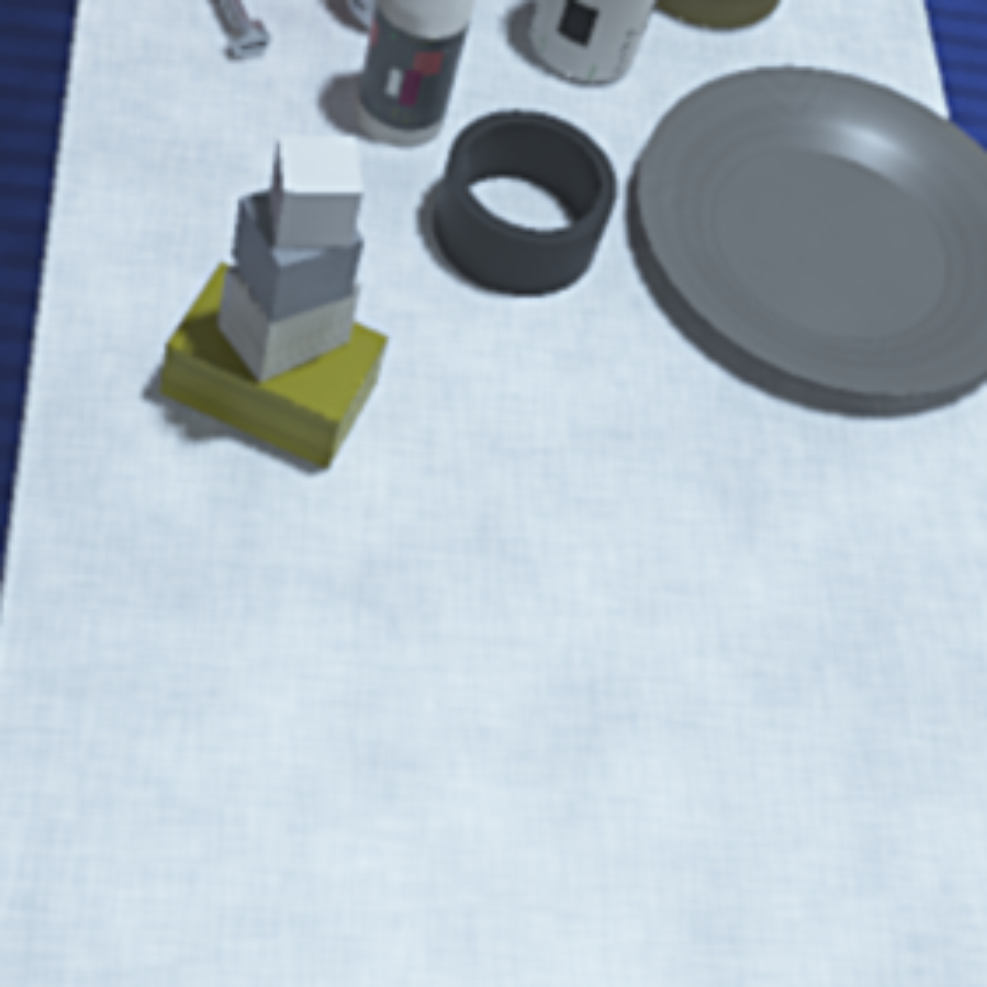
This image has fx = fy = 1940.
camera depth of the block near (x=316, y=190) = 85 centimeters
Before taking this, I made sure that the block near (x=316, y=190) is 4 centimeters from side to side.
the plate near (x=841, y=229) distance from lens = 115 centimeters
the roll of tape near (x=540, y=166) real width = 9 centimeters
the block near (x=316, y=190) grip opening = 4 centimeters
